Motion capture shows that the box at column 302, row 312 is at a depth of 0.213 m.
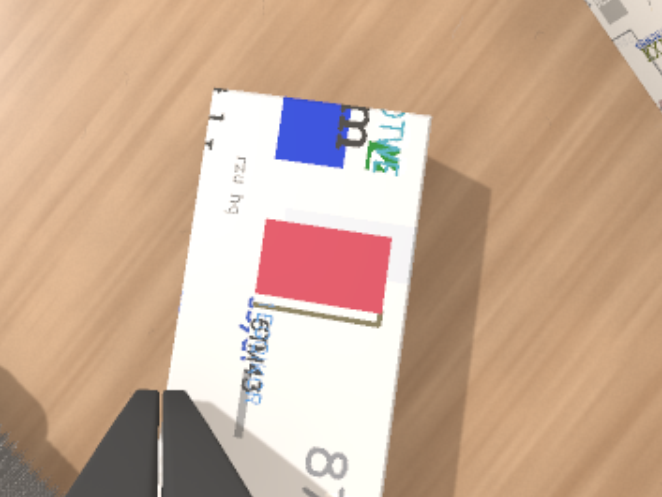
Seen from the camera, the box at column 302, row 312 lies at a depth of 0.213 m.
